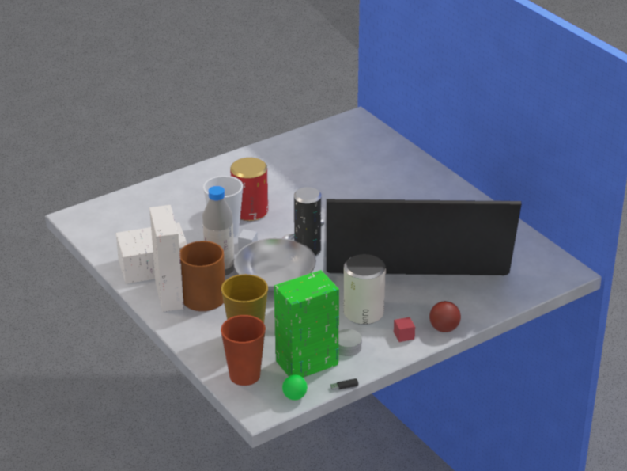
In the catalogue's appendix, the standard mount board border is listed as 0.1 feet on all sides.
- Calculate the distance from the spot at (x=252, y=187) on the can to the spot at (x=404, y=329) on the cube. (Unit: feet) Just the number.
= 1.6
